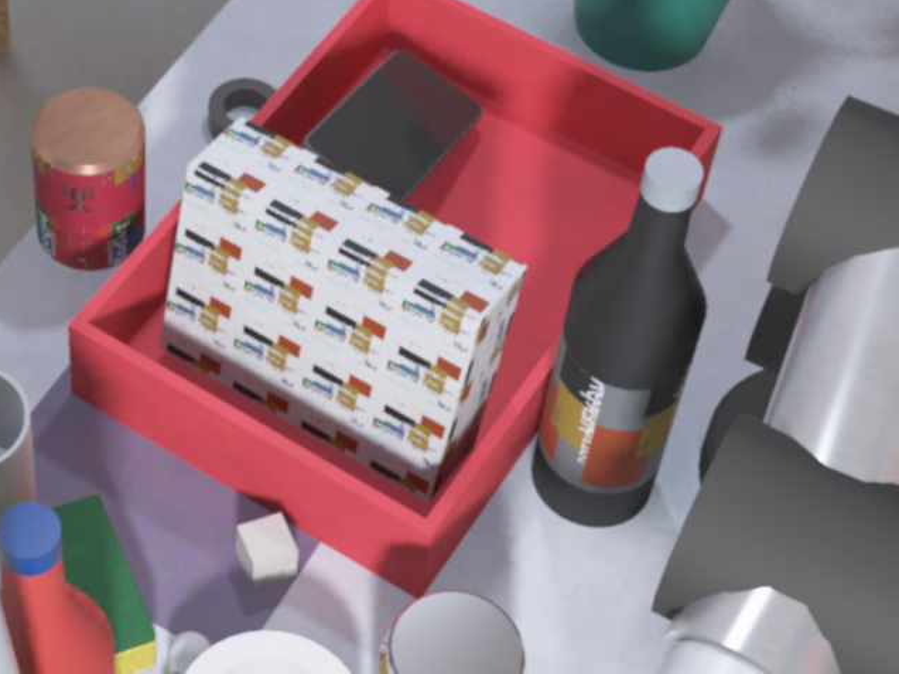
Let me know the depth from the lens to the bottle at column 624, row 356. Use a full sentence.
Measured from the camera, the bottle at column 624, row 356 is 1.28 metres away.
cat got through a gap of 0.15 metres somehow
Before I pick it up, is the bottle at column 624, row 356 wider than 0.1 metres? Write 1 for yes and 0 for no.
0
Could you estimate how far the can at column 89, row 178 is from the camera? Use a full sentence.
The depth of the can at column 89, row 178 is 1.46 metres.
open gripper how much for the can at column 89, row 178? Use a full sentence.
The width of the can at column 89, row 178 is 0.07 metres.
